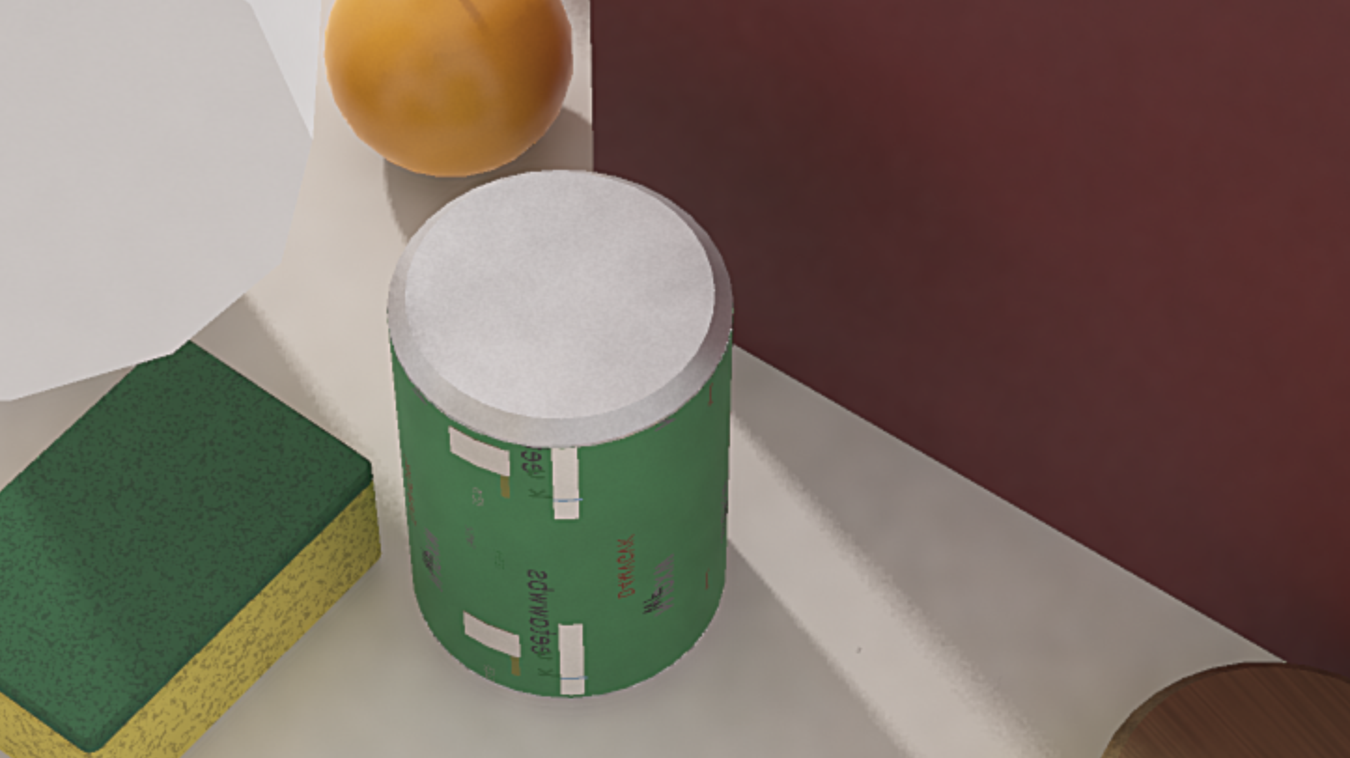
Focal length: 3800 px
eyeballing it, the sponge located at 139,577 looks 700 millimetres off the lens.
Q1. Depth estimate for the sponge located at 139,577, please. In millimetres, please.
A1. Roughly 852 millimetres.

